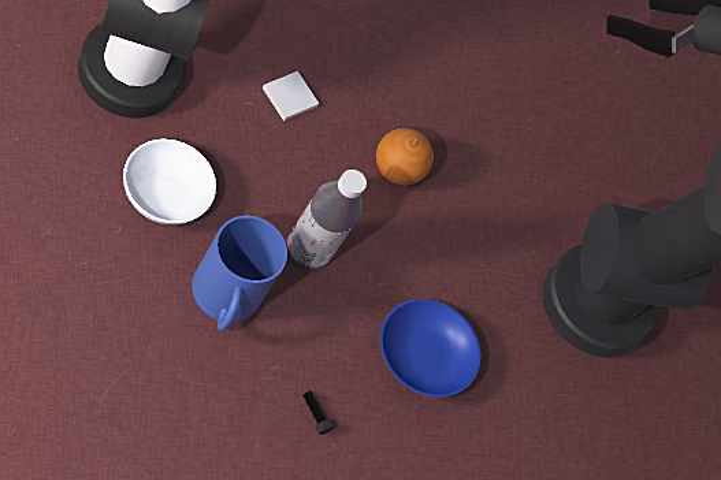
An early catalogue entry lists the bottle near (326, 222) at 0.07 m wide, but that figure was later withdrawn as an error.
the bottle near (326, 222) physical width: 0.06 m
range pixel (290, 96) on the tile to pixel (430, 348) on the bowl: 0.37 m
